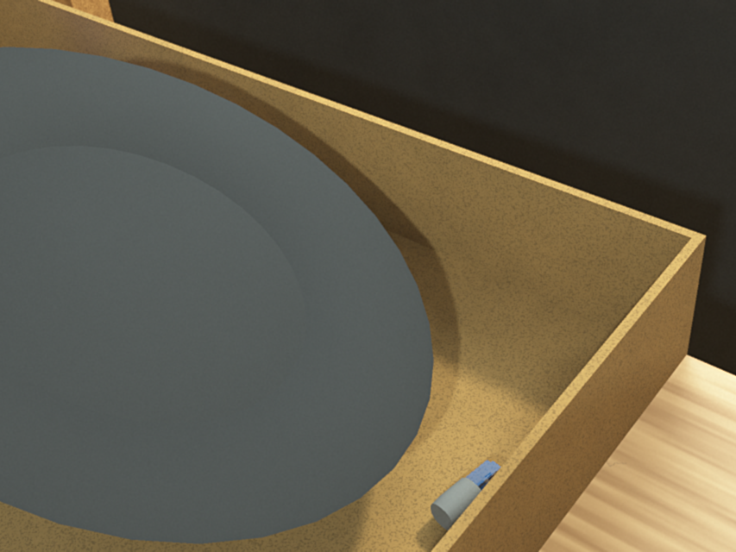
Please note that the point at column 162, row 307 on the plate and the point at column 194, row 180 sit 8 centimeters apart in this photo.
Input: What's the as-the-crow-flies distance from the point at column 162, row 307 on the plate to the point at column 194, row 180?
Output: As the crow flies, the point at column 162, row 307 on the plate to the point at column 194, row 180 is 8 centimeters.
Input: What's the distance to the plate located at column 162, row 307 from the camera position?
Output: The plate located at column 162, row 307 is at a depth of 40 centimeters.
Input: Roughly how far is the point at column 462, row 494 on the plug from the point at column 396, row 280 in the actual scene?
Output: Straight-line distance, the point at column 462, row 494 on the plug to the point at column 396, row 280: 10 centimeters.
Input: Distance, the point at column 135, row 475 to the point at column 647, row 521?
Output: A straight line from the point at column 135, row 475 to the point at column 647, row 521 would be 20 centimeters long.
